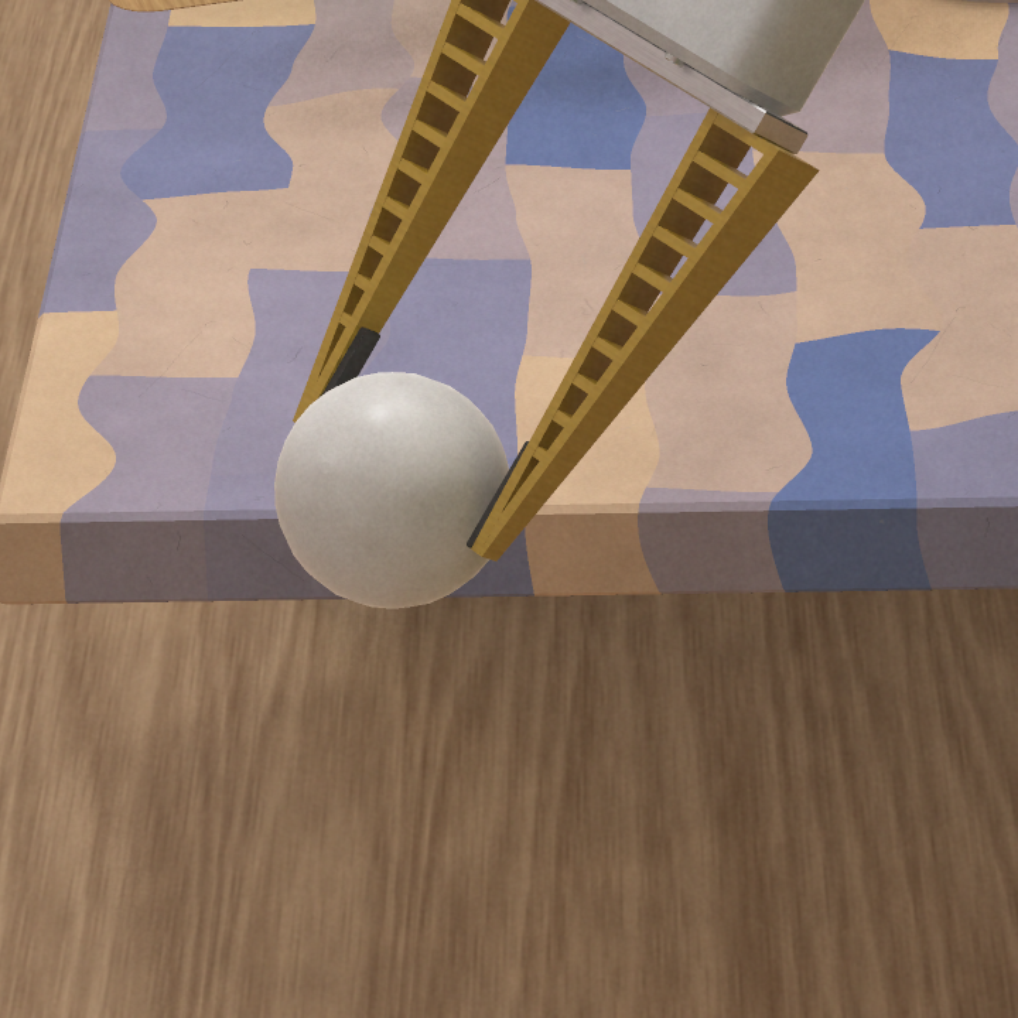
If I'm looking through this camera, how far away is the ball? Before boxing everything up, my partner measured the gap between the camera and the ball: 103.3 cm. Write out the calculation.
Depth ≈ 103.3 cm (given)
Answer: 103.3 cm
